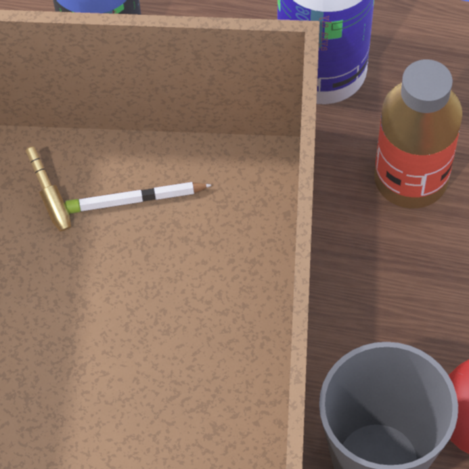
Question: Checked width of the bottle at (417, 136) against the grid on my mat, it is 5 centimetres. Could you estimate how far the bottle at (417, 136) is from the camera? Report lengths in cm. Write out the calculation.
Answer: Physical size = 5.0 cm (from the question)
Edges: (380, 126), (457, 141)
Size in pixels = √((457 − 380)² + (141 − 126)²) = 78 px
Focal length ≈ 1450 px
Distance from the camera = focal length × physical size / size in pixels = 1450 × 5.0 / 78 = 92.9 cm
